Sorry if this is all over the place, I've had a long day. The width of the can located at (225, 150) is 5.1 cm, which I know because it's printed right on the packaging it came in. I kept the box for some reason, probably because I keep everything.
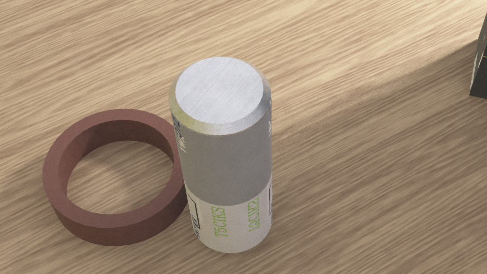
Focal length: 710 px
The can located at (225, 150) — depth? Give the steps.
Actual span ≈ 5.1 cm, as given
Edges: (179, 155), (271, 154)
Span in pixels = √((271 - 179)² + (155 - 154)²) = 92 px
Distance = focal length × actual span / span in pixels = 710 × 5.1 / 92 = 39.4 cm
